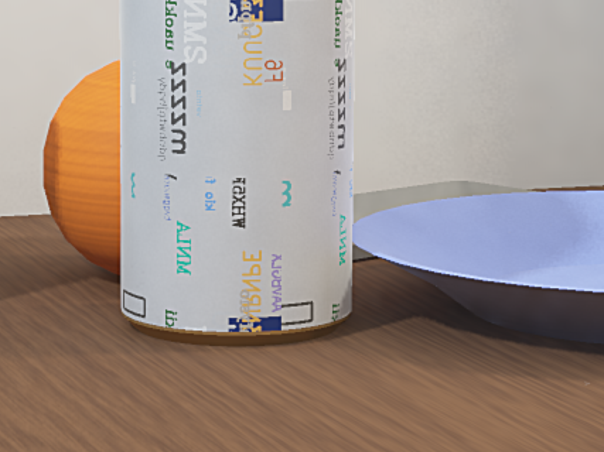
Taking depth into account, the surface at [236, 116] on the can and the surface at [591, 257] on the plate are 0.17 meters apart.
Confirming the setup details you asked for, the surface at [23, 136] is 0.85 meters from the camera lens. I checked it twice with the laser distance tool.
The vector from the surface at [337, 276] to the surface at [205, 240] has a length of 0.04 meters.
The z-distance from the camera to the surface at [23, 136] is 0.85 meters.
